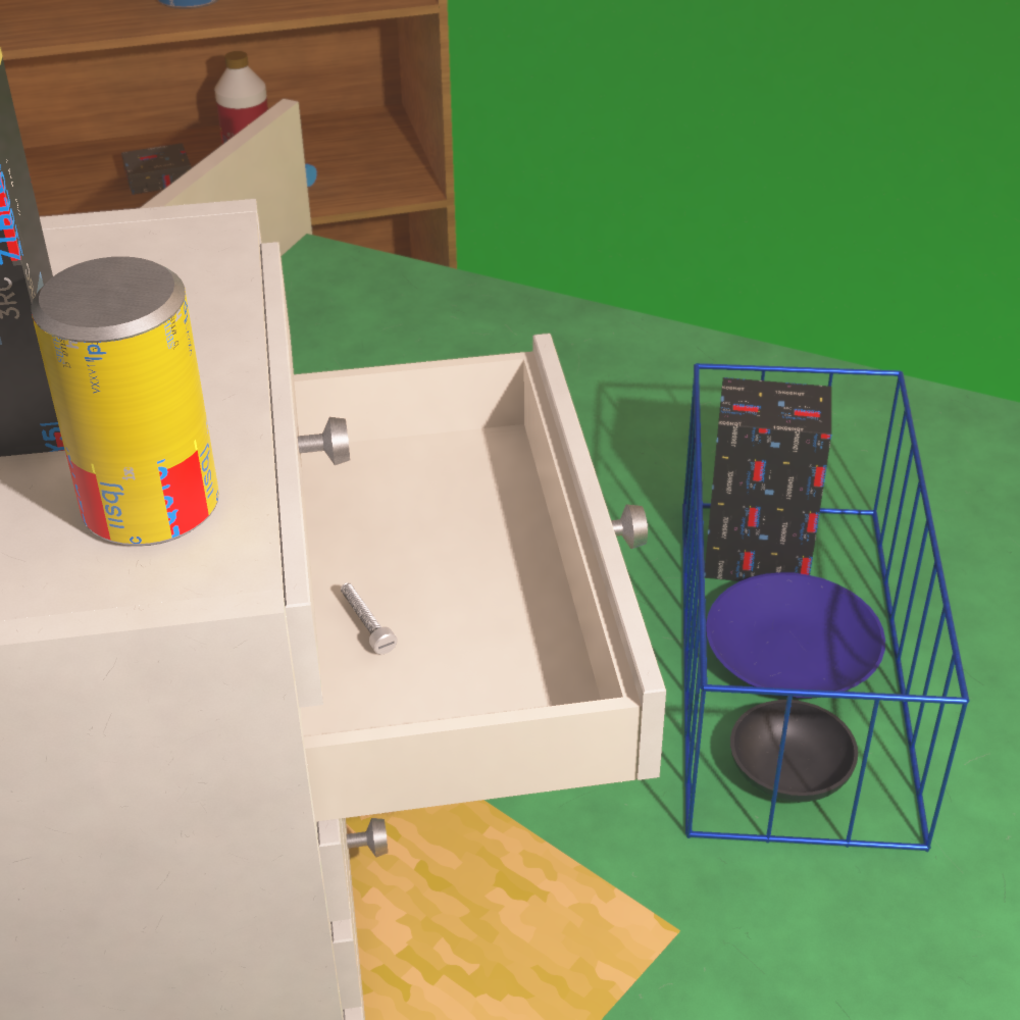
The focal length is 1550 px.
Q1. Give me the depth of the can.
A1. 67 cm, roughly.

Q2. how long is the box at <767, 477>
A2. 17.5 cm, roughly.

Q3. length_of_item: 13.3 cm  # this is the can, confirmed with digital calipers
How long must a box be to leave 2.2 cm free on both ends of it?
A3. That would be 17.7 cm.

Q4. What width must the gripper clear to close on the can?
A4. 6.4 cm wide.

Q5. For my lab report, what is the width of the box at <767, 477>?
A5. 9.3 cm

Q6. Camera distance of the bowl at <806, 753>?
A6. The camera is 122.5 cm from the bowl at <806, 753>.

